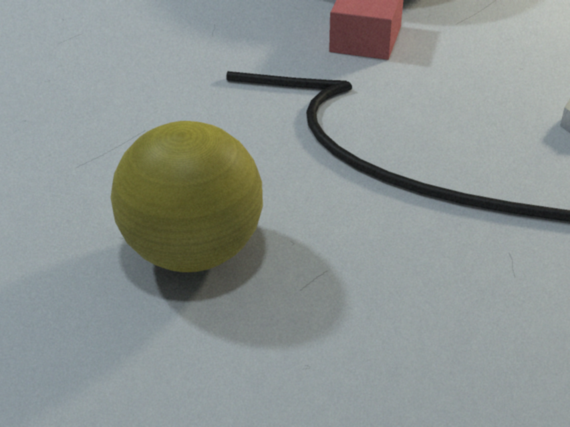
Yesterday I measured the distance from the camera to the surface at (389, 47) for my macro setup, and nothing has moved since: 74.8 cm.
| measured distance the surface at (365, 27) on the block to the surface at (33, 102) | 27.5 cm |
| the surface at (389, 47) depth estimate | 74.8 cm |
